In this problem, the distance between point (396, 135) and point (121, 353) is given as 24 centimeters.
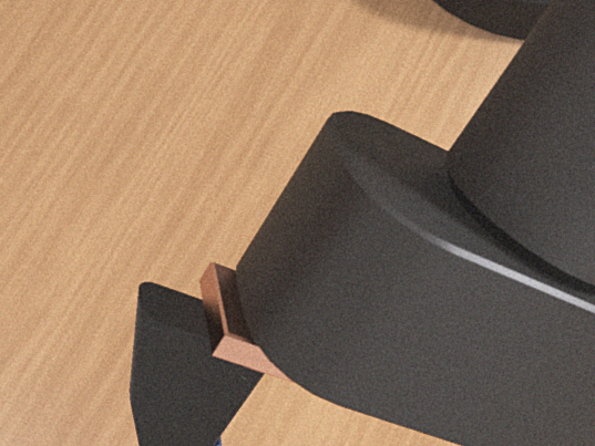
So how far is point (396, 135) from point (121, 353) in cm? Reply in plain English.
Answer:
24 centimeters, as you mentioned.
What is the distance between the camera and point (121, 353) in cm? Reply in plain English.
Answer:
Depth: 41.4 centimeters.
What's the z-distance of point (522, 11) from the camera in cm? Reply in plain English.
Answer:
The camera is 45.5 centimeters from point (522, 11).
